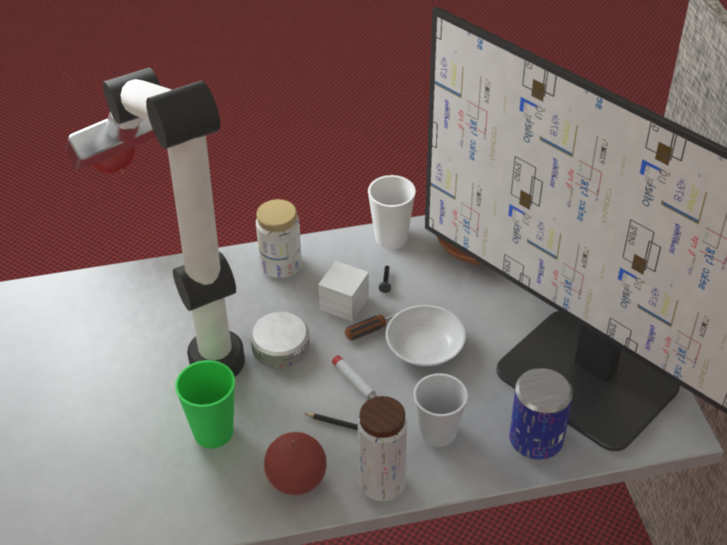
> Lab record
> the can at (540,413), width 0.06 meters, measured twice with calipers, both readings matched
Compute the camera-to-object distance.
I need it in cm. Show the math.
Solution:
True size: about 6.0 cm (given)
Endpoints: (513, 409), (568, 418)
Apparent size = sqrt((568 - 513)^2 + (418 - 409)^2) = 56 px
Focal length: about 1150 px
Distance = focal length * true size / apparent size = 1150 * 6.0 / 56 = 123.2 cm
